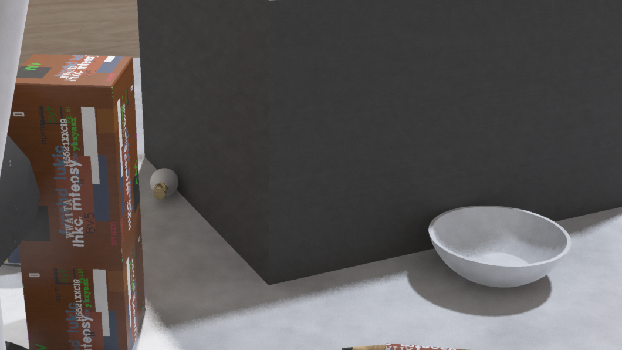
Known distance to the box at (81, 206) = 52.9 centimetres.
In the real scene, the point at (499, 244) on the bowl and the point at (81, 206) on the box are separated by 30.6 centimetres, point to point.
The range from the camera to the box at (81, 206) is 52.9 centimetres.
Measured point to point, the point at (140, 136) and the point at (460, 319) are 40.2 centimetres apart.
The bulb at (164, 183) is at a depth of 76.7 centimetres.
